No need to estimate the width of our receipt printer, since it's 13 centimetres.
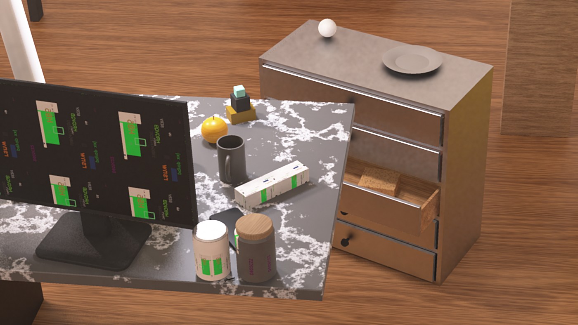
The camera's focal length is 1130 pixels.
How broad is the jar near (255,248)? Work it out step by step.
Distance from the camera: about 230.2 cm
Opposite edges: (235, 249), (275, 247)
Size in pixels = sqrt((275 - 235)^2 + (249 - 247)^2) = 40 px
Actual size = distance from the camera * size in pixels / focal length = 230.2 * 40 / 1130 = 8.1 cm
